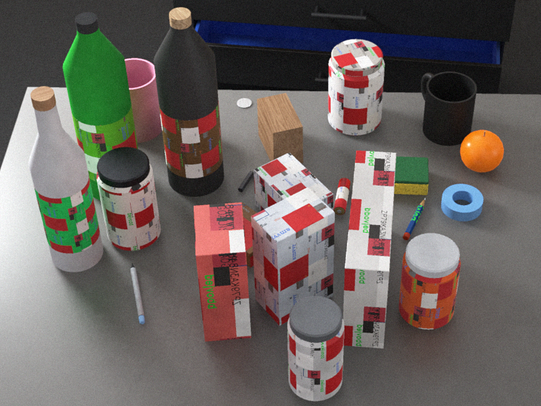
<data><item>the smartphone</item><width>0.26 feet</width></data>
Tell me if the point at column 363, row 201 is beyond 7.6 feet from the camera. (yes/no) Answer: No.
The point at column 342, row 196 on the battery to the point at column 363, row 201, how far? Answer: 0.7 feet.
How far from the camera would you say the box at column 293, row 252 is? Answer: 4.7 feet.
